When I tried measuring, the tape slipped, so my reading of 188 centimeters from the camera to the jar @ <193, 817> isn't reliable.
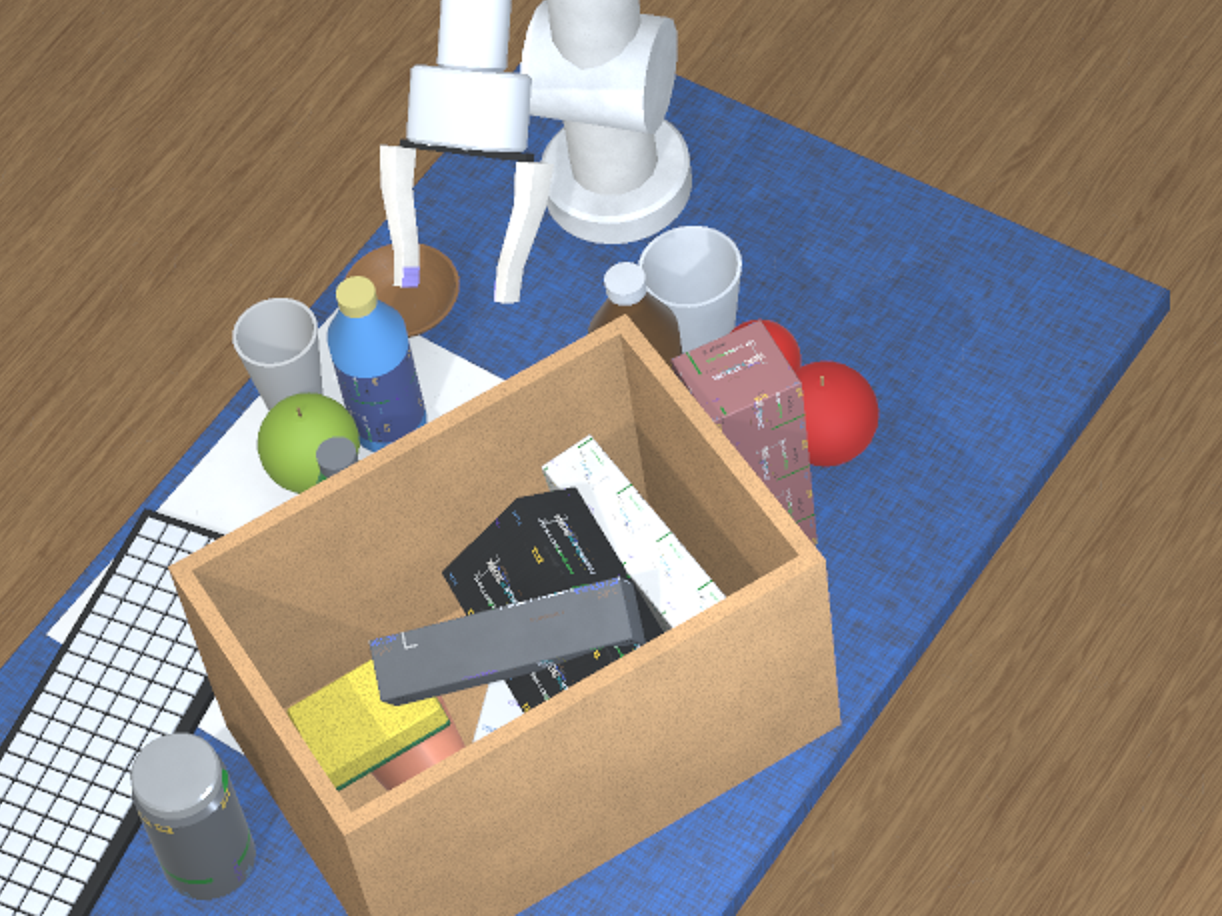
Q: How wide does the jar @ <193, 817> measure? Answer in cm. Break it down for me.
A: Distance: about 249.6 cm
Edges: (149, 834), (236, 797)
Apparent span = sqrt((236 - 149)^2 + (834 - 797)^2) = 95 px
Focal length: about 3530 px
Actual span = distance * apparent span / focal length = 249.6 * 95 / 3530 = 6.7 cm
